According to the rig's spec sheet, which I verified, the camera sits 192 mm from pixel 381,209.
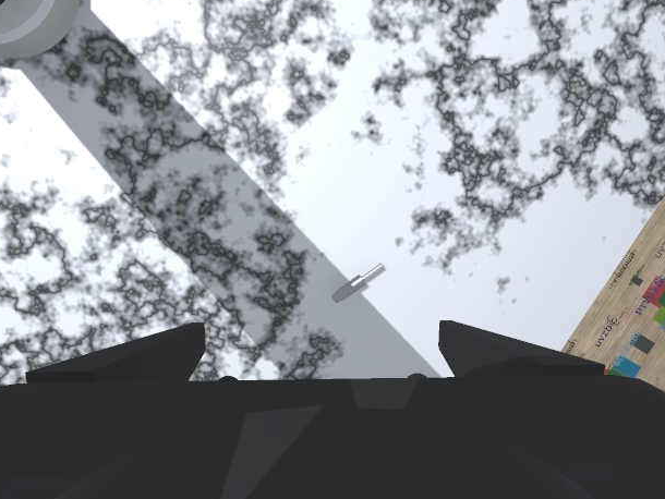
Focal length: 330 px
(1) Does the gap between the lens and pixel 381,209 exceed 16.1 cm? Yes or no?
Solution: Yes.
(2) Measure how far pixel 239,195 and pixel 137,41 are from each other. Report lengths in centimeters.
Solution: 9.4 cm.
